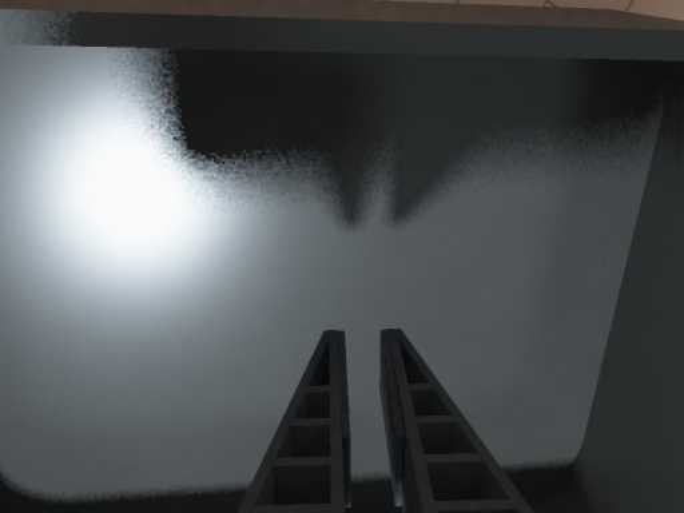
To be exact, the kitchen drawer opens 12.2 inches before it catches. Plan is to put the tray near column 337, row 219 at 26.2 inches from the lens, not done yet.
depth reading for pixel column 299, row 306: 6.7 inches
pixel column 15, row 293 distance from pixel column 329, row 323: 3 inches
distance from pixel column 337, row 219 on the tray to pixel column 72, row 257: 2.5 inches
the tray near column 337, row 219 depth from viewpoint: 6.3 inches
